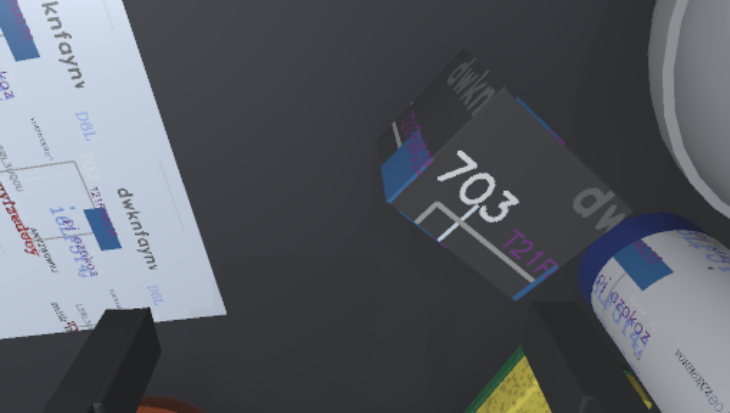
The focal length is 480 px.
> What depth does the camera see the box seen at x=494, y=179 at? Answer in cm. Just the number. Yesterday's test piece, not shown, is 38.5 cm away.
15
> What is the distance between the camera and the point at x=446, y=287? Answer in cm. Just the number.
24
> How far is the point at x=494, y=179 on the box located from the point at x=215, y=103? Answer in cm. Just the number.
11.2
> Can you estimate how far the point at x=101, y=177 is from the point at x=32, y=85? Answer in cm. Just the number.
4.4
